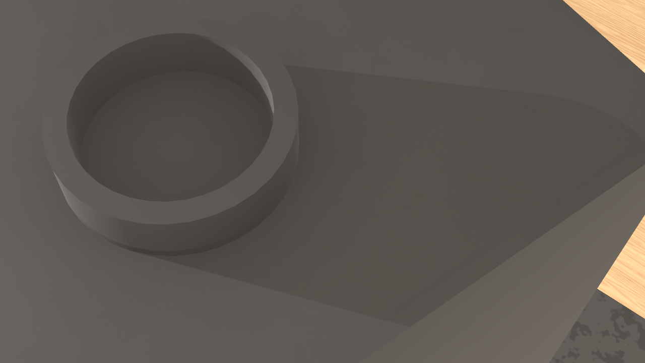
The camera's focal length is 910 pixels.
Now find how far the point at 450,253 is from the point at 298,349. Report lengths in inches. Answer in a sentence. Going straight from the point at 298,349 to the point at 450,253 covers 2.6 inches.
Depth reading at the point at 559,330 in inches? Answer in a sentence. The point at 559,330 is at a depth of 20.8 inches.
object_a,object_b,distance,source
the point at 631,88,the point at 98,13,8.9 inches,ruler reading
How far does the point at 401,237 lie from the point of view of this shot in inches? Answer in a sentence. The depth of the point at 401,237 is 13.2 inches.
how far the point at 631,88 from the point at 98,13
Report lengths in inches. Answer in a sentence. As the crow flies, the point at 631,88 to the point at 98,13 is 8.9 inches.
